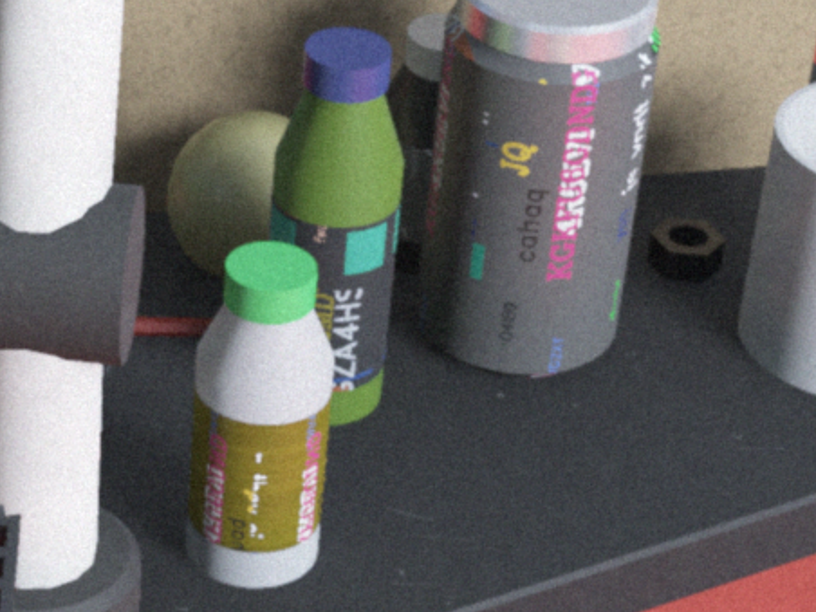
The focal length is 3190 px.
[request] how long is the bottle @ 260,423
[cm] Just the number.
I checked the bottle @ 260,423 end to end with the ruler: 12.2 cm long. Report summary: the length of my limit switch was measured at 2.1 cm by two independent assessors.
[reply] 12.2
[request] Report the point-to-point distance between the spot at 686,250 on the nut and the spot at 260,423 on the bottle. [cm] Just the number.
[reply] 27.4
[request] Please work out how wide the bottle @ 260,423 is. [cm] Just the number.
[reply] 4.5
